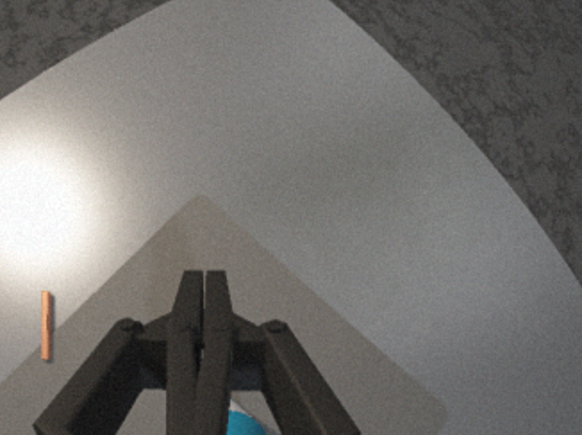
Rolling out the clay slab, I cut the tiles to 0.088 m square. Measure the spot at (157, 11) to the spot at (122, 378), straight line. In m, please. 0.473
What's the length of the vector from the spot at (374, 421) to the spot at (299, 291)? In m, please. 0.155
